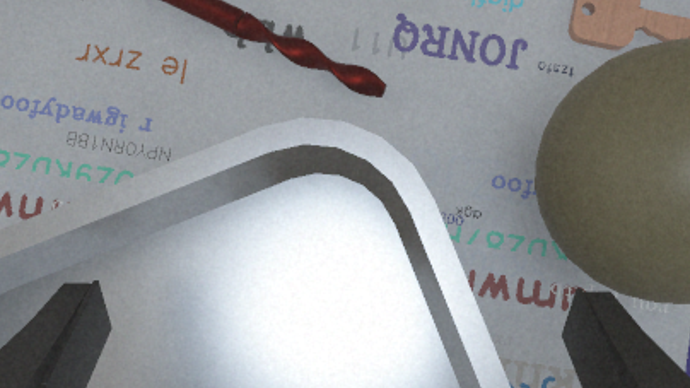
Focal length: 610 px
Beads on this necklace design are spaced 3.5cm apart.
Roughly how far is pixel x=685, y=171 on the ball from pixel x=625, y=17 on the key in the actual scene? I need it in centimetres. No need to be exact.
8cm.
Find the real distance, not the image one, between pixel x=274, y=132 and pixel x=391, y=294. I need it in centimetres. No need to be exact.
7cm.
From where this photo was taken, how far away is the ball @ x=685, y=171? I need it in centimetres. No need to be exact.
12cm.
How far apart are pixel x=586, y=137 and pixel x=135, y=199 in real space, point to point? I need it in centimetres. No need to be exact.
10cm.
